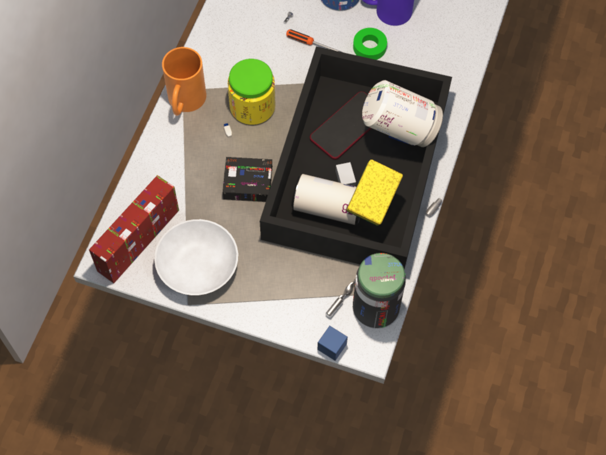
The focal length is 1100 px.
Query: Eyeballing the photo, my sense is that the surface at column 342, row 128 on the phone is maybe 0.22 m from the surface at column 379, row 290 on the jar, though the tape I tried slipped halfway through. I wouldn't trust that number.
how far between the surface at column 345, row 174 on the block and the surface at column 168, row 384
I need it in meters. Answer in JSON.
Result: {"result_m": 0.81}
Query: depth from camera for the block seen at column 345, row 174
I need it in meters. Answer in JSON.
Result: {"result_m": 1.99}
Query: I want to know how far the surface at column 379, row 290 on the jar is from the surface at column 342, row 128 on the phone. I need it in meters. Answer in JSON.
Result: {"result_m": 0.41}
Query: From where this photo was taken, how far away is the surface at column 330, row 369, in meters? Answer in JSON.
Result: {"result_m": 2.55}
